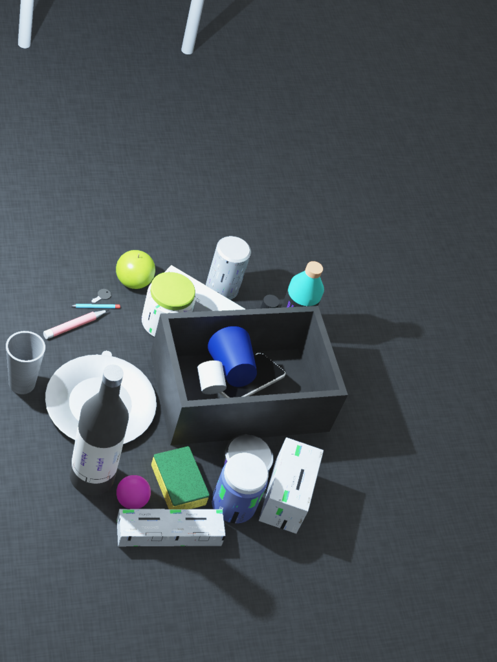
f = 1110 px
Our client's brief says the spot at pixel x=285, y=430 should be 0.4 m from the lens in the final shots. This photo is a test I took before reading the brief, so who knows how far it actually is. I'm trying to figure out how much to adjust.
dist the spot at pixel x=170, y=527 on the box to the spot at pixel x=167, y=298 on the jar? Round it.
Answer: About 0.4 m, straight-line.
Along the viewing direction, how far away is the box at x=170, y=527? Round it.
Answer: 1.8 m from the camera.
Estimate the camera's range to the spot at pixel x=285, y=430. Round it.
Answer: Around 2 m.
